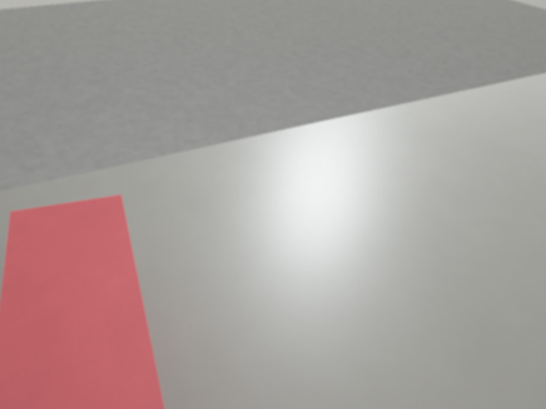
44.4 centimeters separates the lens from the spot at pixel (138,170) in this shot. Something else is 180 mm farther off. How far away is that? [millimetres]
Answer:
That would be 624 mm.
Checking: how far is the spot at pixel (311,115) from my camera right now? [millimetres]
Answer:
2526 mm.
